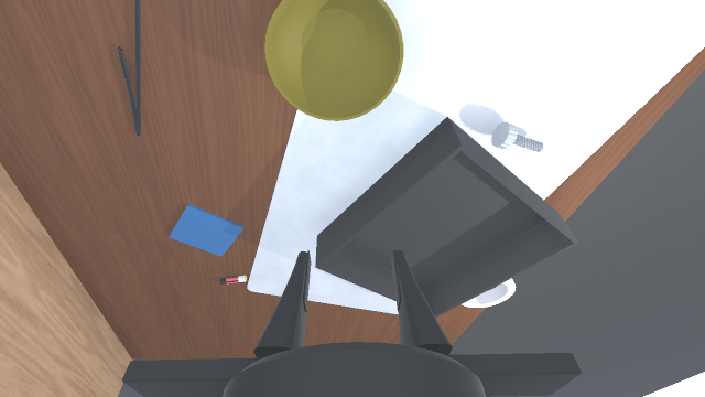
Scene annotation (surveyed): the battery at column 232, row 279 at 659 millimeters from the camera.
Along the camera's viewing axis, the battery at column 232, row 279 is 659 millimeters out.
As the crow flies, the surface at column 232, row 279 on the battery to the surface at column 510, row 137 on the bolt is 564 millimeters.
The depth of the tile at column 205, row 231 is 564 millimeters.
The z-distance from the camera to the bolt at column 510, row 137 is 421 millimeters.
